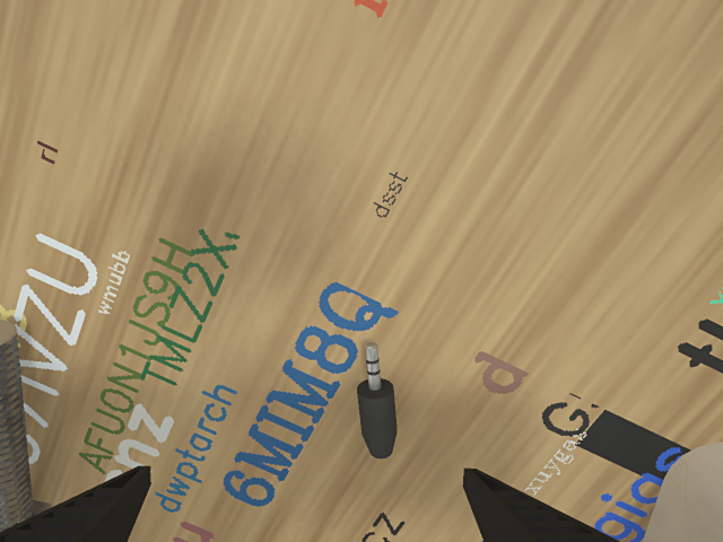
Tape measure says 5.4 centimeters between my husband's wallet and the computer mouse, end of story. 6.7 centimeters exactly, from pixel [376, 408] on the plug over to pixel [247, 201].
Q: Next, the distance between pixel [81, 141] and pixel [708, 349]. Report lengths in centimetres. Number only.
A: 17.7
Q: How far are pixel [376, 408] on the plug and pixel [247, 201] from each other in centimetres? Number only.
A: 6.7
